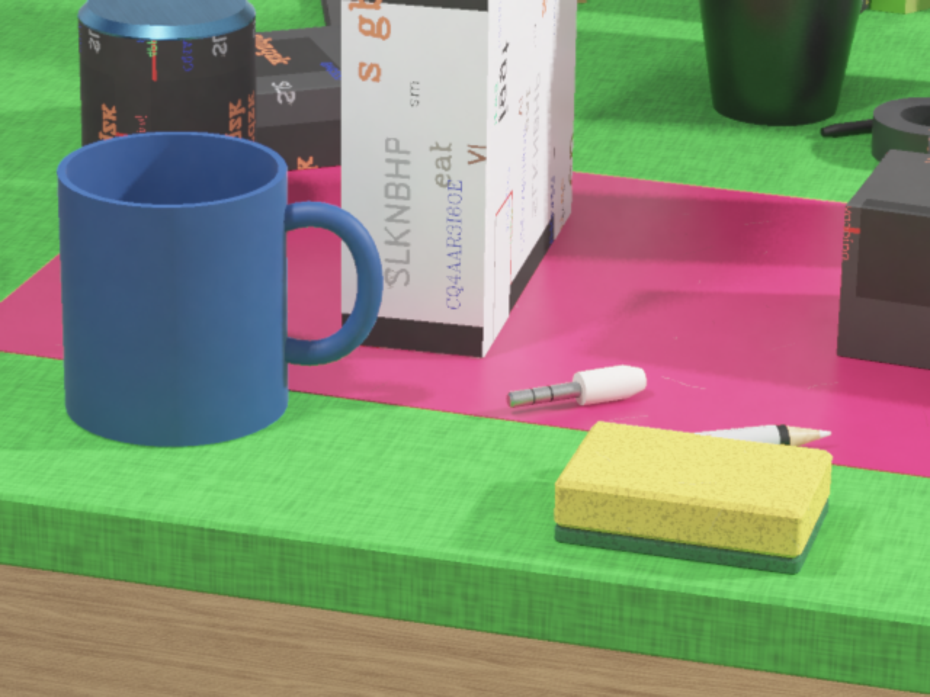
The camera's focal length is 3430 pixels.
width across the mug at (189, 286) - 12.1 cm
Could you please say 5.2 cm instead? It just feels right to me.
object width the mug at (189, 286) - 12.1 cm
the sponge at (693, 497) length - 9.8 cm
